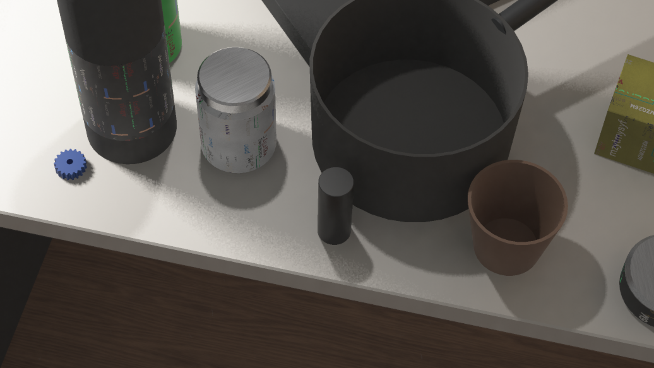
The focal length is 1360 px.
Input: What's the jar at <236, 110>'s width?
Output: Close to 7.1 centimetres.
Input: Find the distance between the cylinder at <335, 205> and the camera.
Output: I'd say 120.9 centimetres.
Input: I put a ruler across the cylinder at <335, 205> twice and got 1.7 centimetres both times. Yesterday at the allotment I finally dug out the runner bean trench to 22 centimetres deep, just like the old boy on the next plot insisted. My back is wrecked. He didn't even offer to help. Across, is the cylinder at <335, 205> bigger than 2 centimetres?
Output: no
